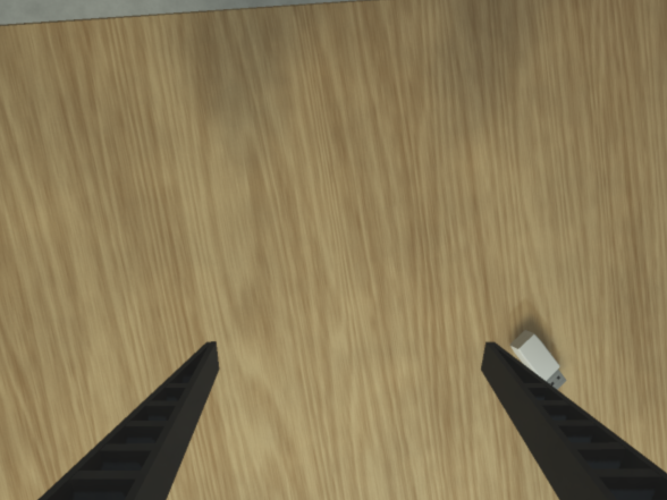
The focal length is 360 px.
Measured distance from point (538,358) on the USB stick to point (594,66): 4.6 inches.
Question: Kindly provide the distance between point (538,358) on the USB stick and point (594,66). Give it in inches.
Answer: 4.6 inches

